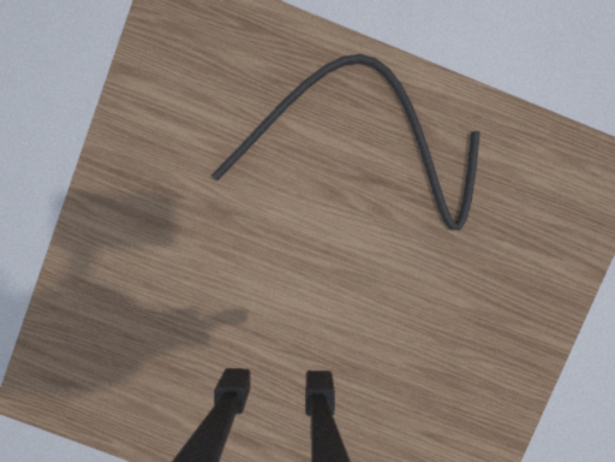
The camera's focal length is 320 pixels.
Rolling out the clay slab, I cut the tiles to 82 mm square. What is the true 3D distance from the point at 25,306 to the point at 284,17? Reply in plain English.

The distance from the point at 25,306 to the point at 284,17 is 284 mm.

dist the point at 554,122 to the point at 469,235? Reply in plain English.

The 3D distance between the point at 554,122 and the point at 469,235 comes to 101 mm.

